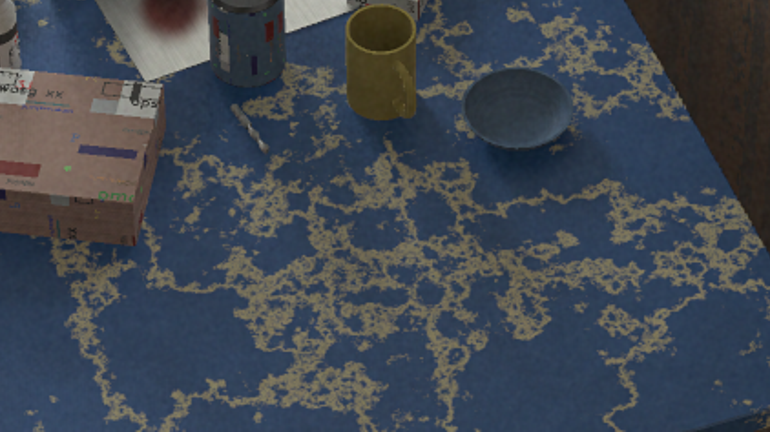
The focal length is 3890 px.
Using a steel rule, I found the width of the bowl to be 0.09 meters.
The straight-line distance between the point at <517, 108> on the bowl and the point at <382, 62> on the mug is 0.13 meters.
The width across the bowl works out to 0.09 meters.
